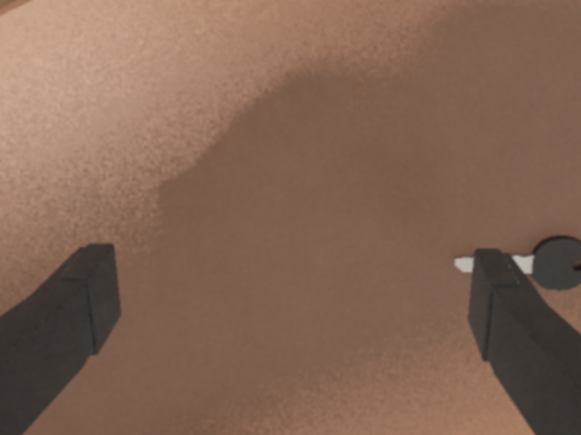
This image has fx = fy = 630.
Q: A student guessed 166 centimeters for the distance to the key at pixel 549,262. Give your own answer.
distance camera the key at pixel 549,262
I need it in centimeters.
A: 20 centimeters
